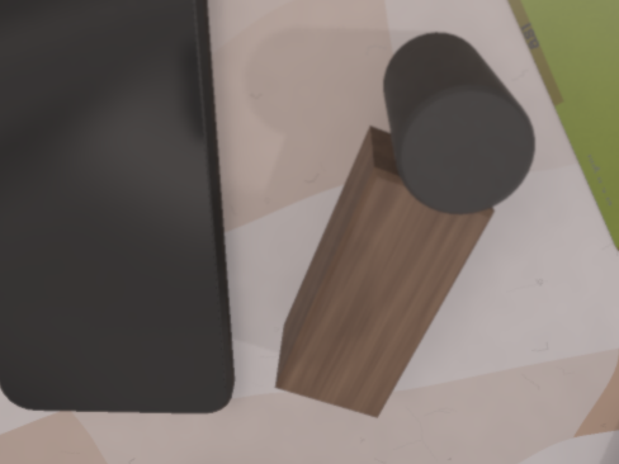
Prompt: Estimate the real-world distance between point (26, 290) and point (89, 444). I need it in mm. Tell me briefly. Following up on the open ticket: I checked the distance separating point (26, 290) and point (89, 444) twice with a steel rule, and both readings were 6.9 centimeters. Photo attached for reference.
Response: Straight line: 69 millimetres.

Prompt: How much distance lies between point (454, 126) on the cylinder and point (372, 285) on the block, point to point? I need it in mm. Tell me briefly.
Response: 51 millimetres

